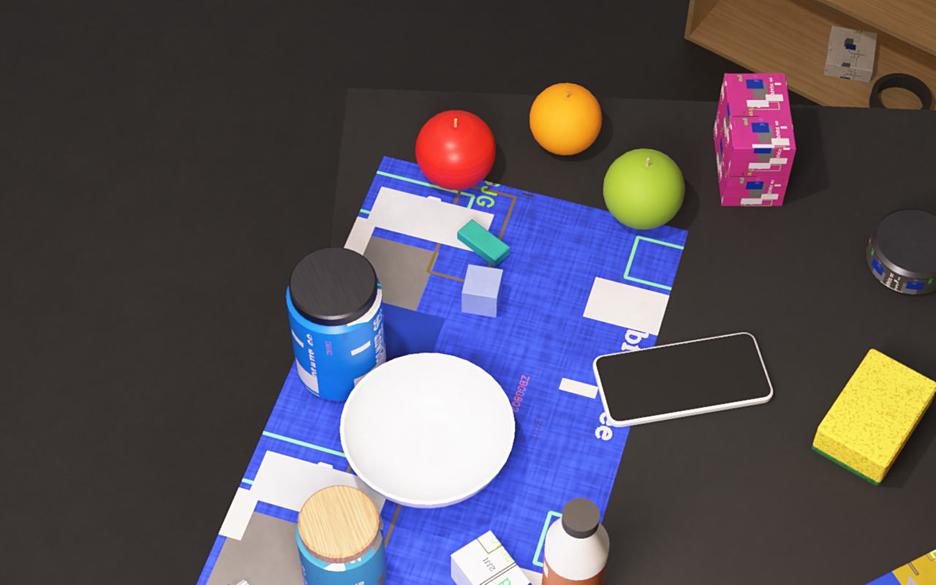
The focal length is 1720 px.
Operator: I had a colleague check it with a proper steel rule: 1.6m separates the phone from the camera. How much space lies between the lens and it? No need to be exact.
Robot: 1.6m
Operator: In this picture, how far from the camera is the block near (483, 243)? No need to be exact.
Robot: 1.7m
